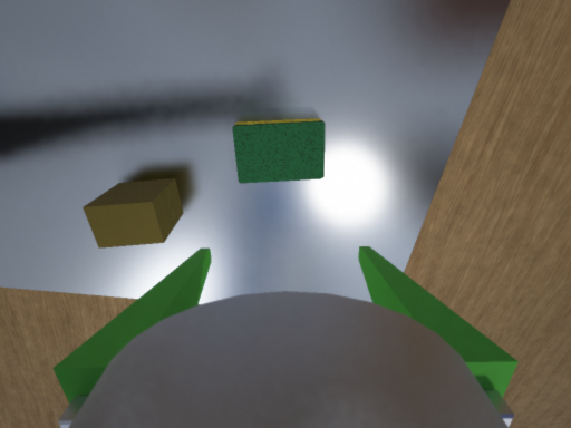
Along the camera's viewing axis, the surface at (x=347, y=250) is 0.452m out.
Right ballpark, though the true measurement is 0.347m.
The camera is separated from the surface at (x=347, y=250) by 0.347m.
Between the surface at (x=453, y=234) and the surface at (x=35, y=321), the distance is 1.776m.
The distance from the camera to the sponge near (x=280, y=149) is 0.268m.
